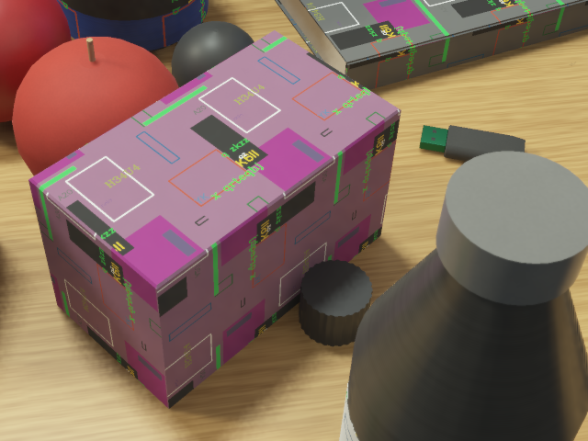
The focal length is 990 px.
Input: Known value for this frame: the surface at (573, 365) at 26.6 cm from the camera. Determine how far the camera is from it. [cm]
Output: 26.6 cm.
